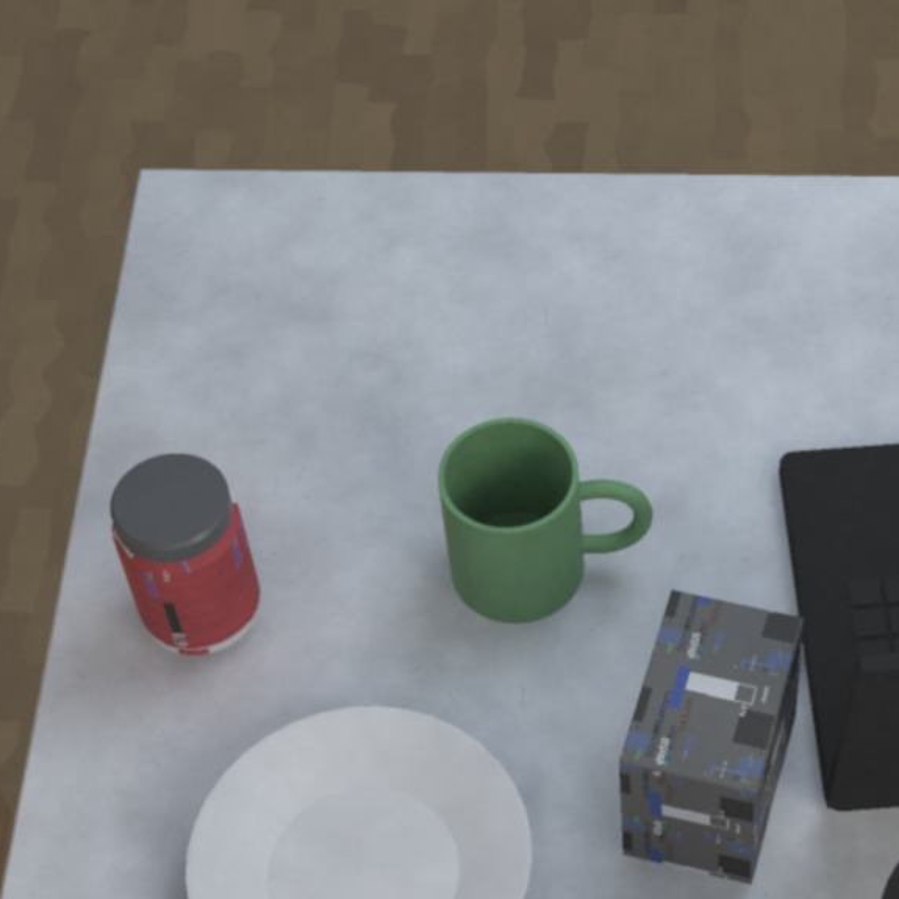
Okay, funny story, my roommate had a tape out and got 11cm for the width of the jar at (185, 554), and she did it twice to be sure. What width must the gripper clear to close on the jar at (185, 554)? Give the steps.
Physical size ≈ 11.0 cm (given)
Answer: 11.0 cm
